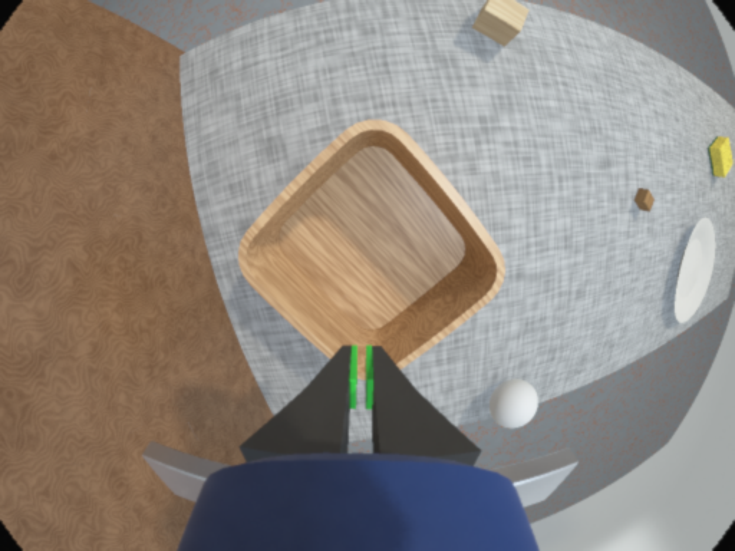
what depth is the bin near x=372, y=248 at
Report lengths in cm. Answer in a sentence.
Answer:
The bin near x=372, y=248 has a depth from the camera of 26.7 cm.
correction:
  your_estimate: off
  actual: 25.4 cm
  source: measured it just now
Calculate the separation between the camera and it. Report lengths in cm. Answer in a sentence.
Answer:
Relative to the camera, the bin near x=372, y=248 sits at a depth of 25.4 cm.
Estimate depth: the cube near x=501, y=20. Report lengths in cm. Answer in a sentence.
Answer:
The cube near x=501, y=20 is at a depth of 14.9 cm.
